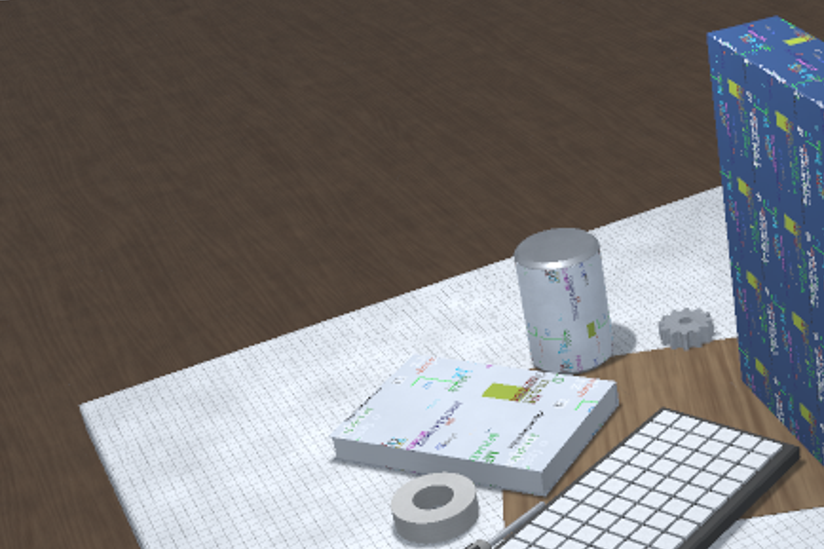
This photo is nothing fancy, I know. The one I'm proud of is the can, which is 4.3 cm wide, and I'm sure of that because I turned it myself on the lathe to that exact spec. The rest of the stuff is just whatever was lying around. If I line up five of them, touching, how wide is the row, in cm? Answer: 21.5 cm.
